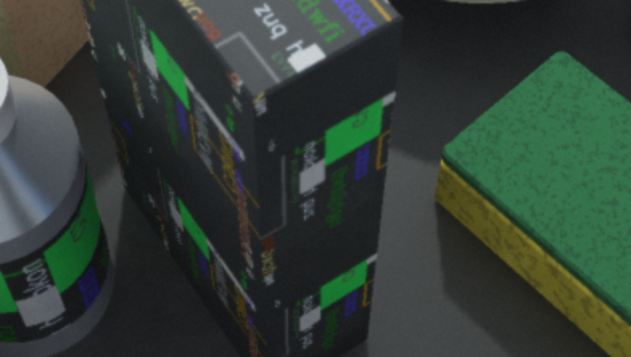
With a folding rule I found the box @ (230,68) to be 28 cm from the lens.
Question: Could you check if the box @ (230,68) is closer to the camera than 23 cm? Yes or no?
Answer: no

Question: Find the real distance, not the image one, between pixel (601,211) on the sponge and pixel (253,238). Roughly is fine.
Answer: 14 cm

